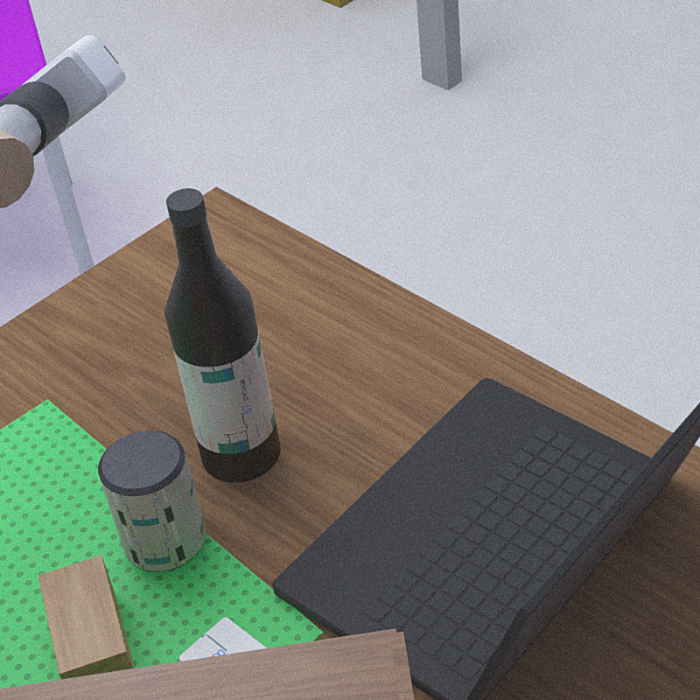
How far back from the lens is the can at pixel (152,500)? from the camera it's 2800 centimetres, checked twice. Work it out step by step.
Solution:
2800 centimetres can't be right, so I'll go by the picture.
Real span ≈ 12.5 cm
Edge pixels: (131, 433), (176, 567)
Span in the image = √((176 - 131)² + (567 - 433)²) = 141 px
Focal length ≈ 1370 px
Depth = focal length · real span / span in the image = 1370 · 12.5 / 141 = 121.5 cm
